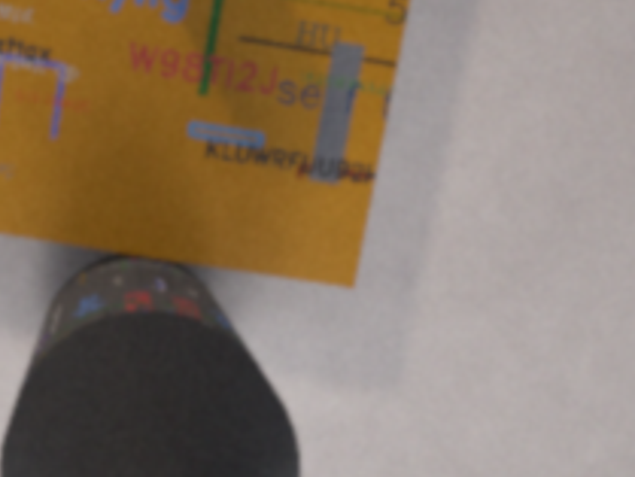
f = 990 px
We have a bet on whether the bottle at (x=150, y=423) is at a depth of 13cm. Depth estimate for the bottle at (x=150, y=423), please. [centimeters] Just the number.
17.3
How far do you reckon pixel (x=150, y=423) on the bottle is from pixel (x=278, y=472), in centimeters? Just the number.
3.1
